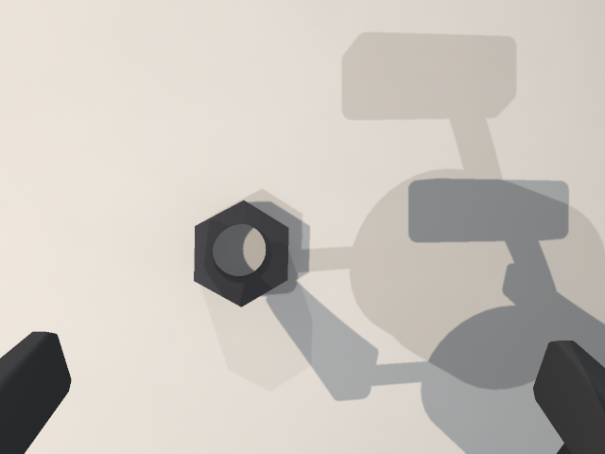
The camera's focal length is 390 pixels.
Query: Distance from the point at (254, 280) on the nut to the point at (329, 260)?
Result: About 1.7 in apart.
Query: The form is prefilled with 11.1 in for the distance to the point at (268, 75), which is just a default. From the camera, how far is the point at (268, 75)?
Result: It's about 7.2 in away.
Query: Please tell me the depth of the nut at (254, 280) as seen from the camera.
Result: Depth: 6.4 in.
